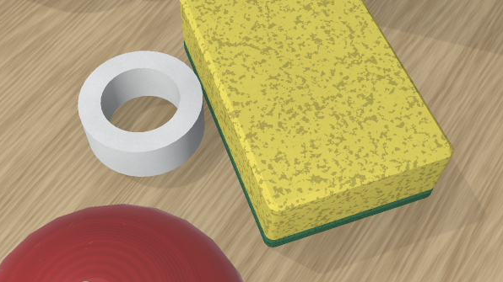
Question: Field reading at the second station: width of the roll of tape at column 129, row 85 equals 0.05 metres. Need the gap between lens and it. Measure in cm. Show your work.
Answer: True size = 5.0 cm (given)
Endpoints: (85, 133), (202, 94)
Apparent size = √((202 - 85)² + (133 - 94)²) = 123 px
Focal length ≈ 650 px
Distance from the camera = focal length × true size / apparent size = 650 × 5.0 / 123 = 26.4 cm
